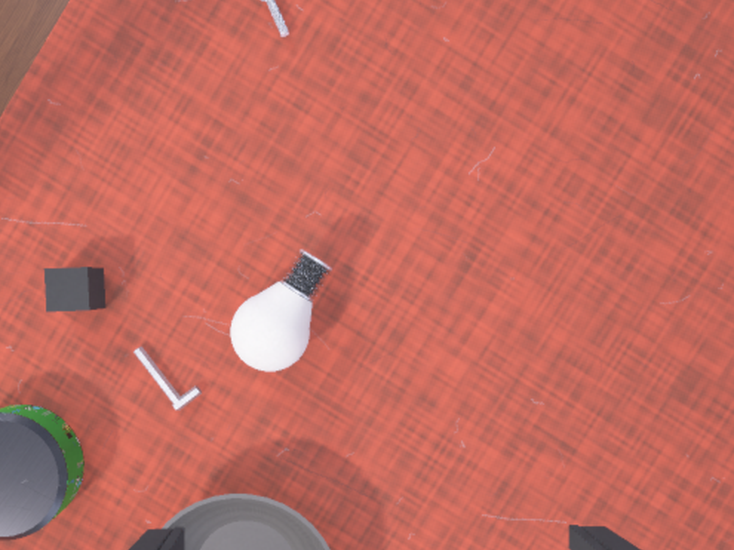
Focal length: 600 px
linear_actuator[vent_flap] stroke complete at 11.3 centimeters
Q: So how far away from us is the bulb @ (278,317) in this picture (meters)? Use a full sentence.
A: Seen from the camera, the bulb @ (278,317) lies at a depth of 0.369 m.
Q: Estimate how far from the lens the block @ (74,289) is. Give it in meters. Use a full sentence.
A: Measured from the camera, the block @ (74,289) is 0.381 m away.
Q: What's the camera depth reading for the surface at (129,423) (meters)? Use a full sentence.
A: In camera coordinates, the surface at (129,423) has a depth of 0.41 m.
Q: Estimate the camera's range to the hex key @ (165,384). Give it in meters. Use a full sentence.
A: Seen from the camera, the hex key @ (165,384) lies at a depth of 0.406 m.
